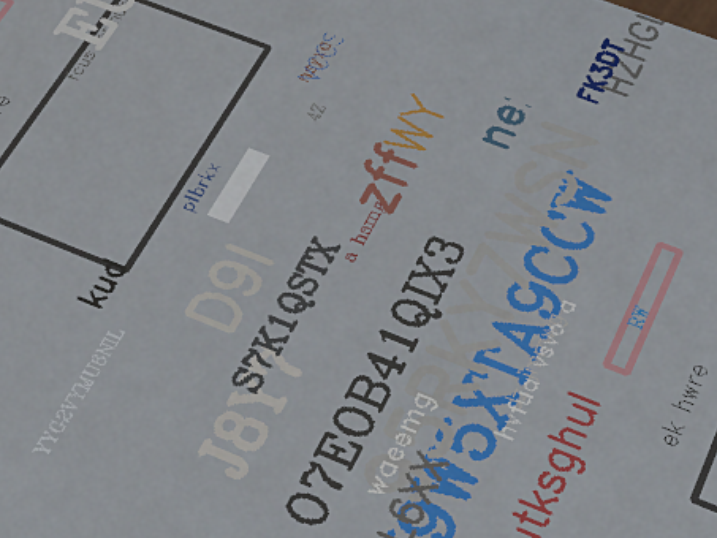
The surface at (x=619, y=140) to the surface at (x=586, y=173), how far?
0.007 m
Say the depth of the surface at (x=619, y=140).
0.248 m
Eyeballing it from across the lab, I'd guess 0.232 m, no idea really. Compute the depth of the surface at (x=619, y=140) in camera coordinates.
0.248 m
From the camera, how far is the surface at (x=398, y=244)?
0.236 m
